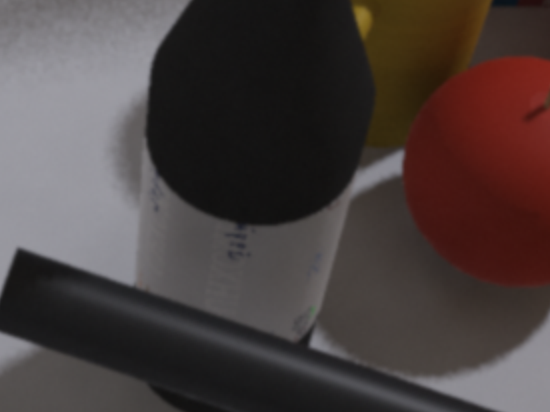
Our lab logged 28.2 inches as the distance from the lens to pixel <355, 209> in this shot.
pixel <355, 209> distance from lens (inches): 28.2
